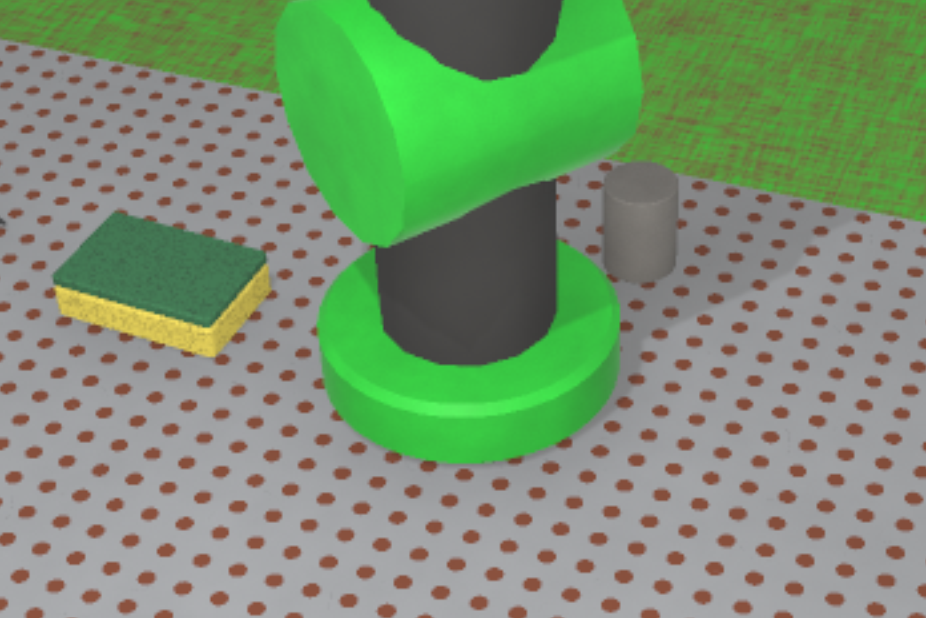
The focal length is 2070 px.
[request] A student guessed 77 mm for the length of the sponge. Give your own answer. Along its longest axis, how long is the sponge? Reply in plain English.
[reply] I make the sponge about 93 mm.
